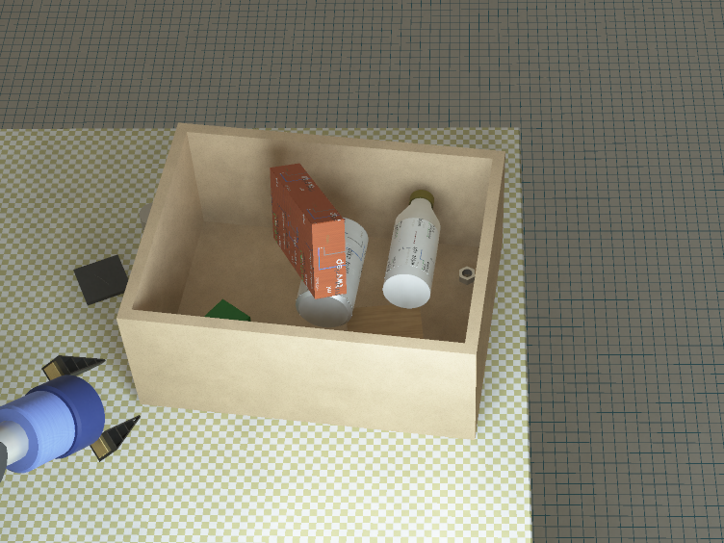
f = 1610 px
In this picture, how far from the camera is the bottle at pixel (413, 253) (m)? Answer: 1.86
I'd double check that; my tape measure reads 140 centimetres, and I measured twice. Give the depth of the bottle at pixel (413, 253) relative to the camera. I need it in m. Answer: 1.4
